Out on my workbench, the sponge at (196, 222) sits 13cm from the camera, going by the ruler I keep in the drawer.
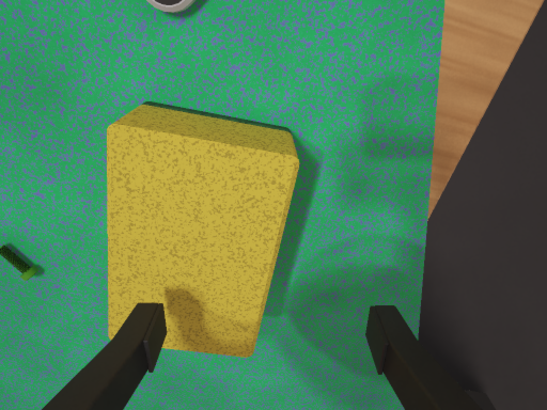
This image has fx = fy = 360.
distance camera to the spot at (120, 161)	11.9cm
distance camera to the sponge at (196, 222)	13cm
